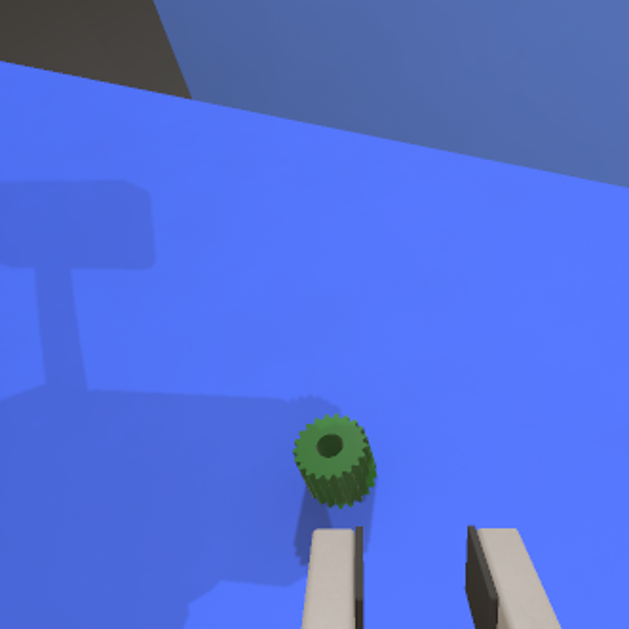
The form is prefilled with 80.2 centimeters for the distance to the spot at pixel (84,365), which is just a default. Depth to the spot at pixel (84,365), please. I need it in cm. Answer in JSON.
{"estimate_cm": 33.8}
